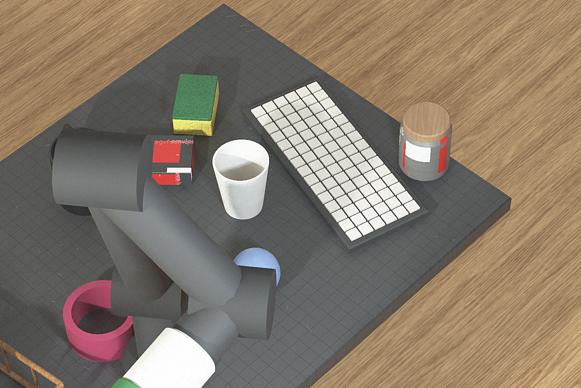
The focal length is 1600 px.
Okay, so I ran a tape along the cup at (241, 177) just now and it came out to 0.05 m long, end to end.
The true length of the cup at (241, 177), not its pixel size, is 0.05 m.
